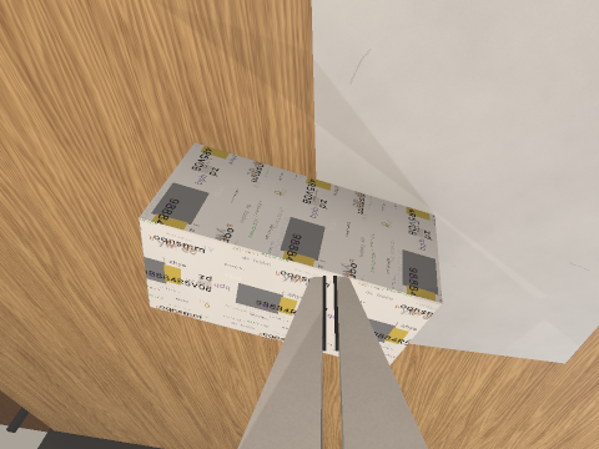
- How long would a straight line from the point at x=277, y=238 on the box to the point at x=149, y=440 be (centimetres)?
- approx 72.9 cm
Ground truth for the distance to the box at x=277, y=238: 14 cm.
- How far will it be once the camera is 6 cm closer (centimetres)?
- Going by the figure you gave, it's 8 cm.
